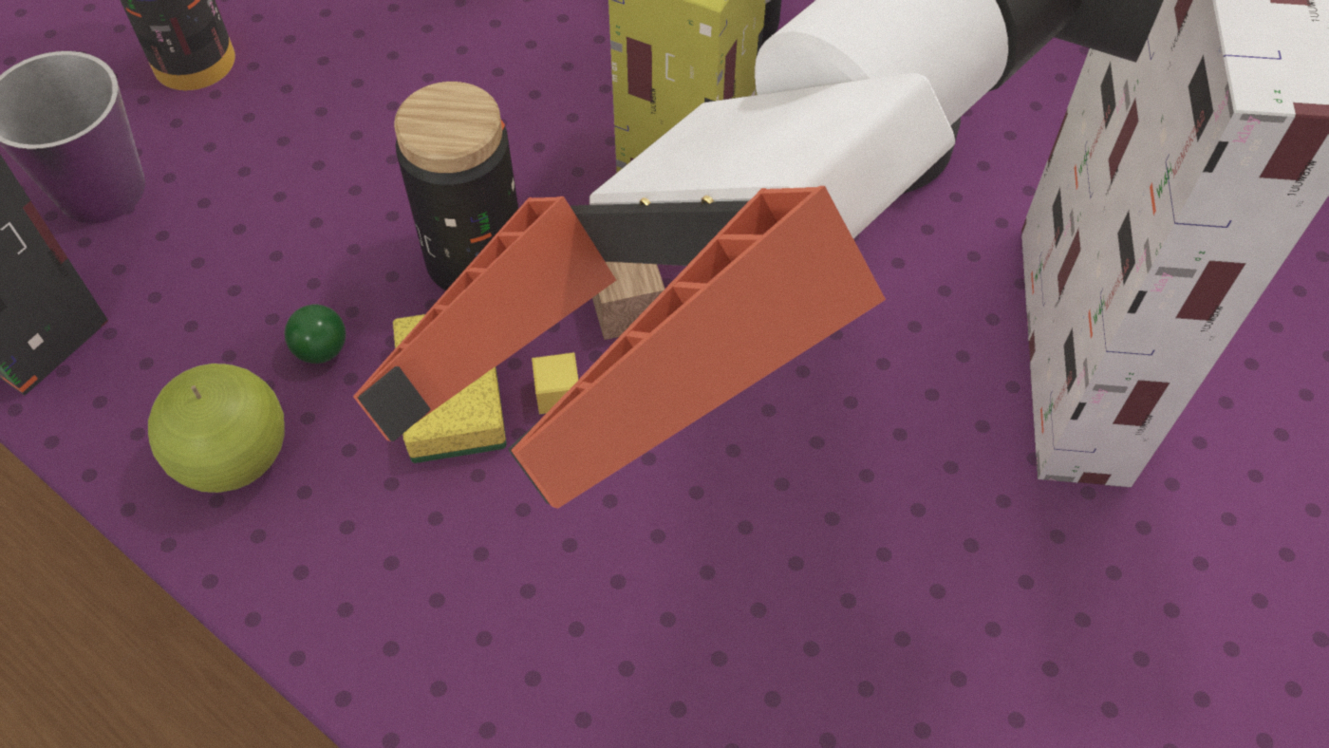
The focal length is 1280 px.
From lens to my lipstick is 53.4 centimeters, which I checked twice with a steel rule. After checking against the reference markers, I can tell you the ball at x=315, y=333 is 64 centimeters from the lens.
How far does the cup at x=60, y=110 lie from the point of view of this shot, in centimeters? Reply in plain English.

The camera sees the cup at x=60, y=110 at a depth of 70.4 centimeters.

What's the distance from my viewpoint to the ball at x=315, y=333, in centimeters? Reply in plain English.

Relative to the camera, the ball at x=315, y=333 sits at a depth of 64 centimeters.

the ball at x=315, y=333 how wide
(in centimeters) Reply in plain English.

The span of the ball at x=315, y=333 from edge to edge is 2.9 centimeters.

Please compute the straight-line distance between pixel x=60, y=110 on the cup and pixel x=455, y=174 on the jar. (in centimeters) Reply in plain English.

A string stretched from pixel x=60, y=110 on the cup to pixel x=455, y=174 on the jar would measure 26 centimeters.

